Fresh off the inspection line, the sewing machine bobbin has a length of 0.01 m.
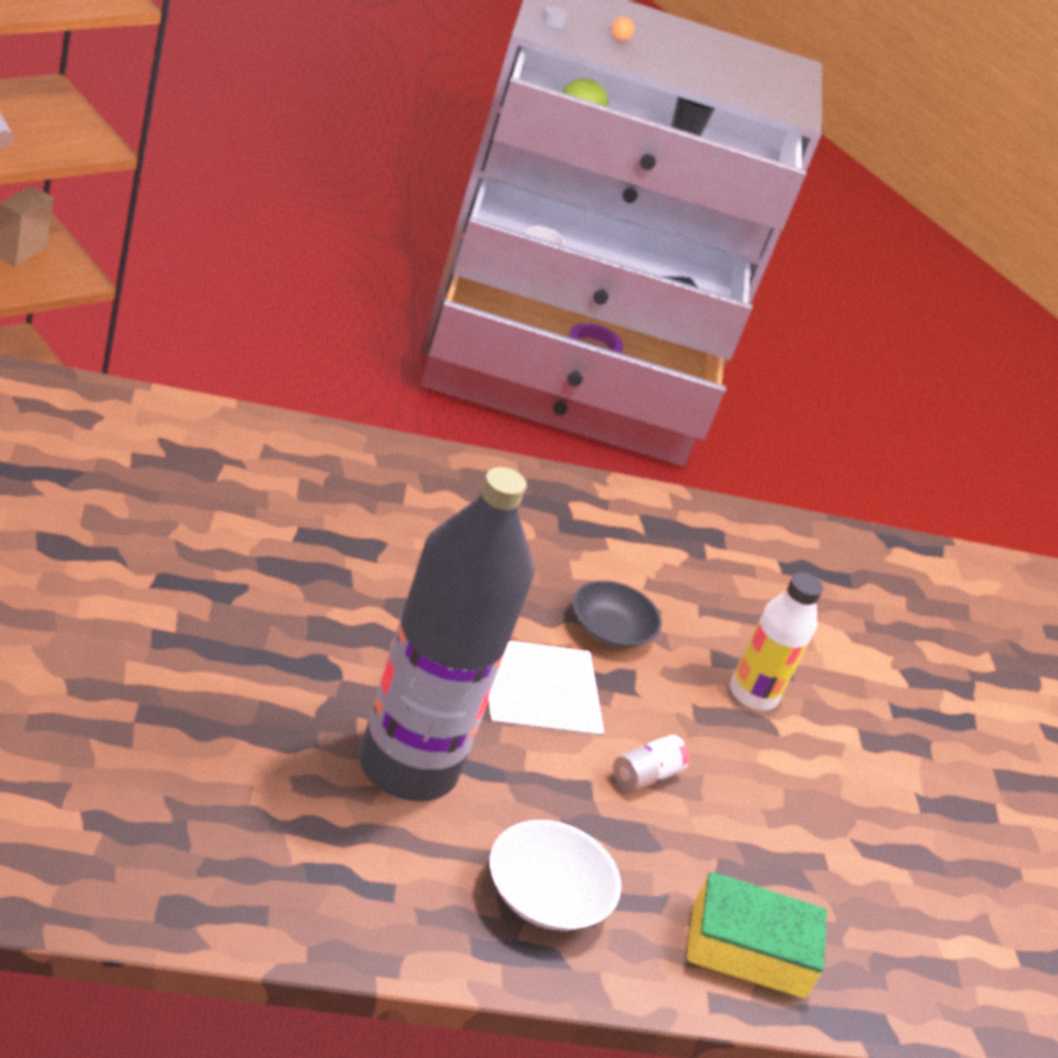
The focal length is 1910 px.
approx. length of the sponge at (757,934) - 0.11 m
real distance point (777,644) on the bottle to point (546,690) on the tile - 0.21 m
